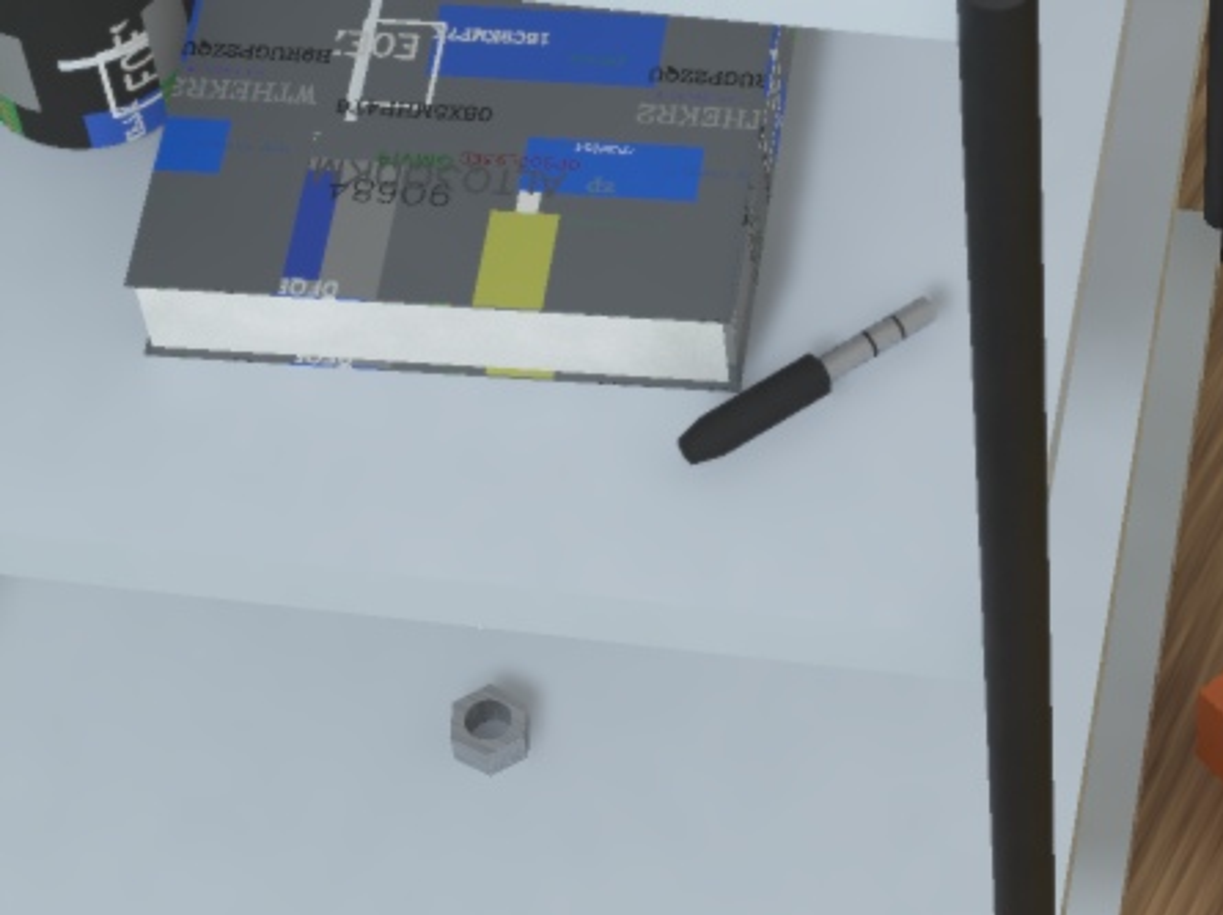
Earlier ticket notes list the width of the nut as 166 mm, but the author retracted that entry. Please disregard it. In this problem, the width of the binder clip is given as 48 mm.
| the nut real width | 20 mm |
